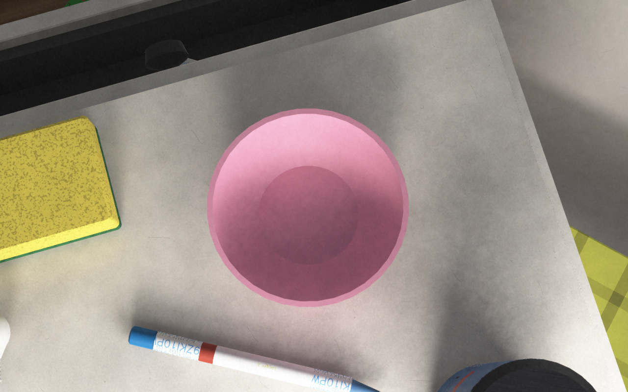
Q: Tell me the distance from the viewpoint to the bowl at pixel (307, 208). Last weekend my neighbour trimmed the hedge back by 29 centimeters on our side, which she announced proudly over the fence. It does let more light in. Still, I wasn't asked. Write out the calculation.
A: Actual size ≈ 10.7 cm
Edges: (207, 211), (408, 204)
Size in pixels = √((408 − 207)² + (211 − 204)²) = 201 px
Focal length ≈ 1000 px
Distance = focal length × actual size / size in pixels = 1000 × 10.7 / 201 = 53.2 cm
